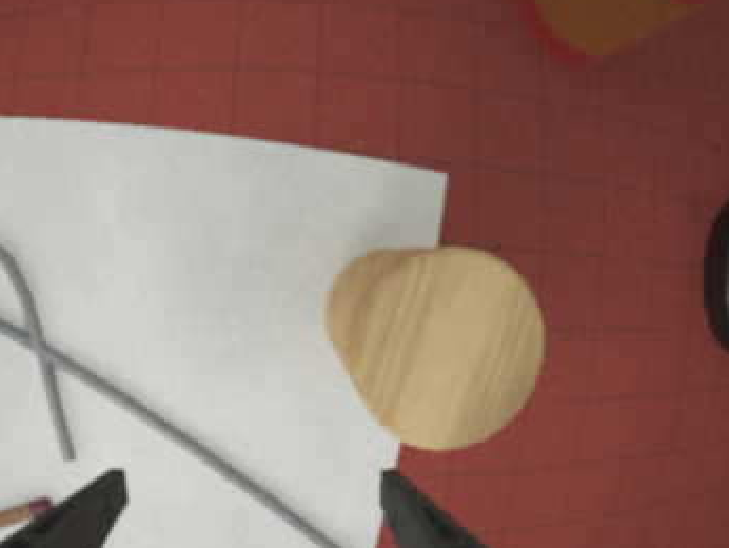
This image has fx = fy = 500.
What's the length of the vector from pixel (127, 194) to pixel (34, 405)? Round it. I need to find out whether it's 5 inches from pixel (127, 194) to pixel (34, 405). about 4 inches
